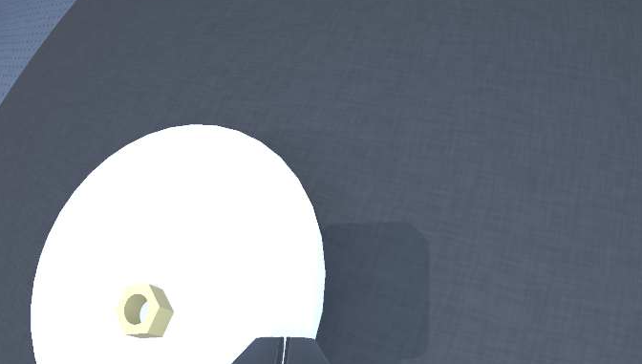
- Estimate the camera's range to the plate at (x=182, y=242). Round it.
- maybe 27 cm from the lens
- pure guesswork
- Close to 22 cm.
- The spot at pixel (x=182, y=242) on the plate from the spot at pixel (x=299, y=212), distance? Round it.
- About 7 cm, straight-line.
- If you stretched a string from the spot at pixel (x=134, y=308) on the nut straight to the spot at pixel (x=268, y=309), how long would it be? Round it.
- ~8 cm
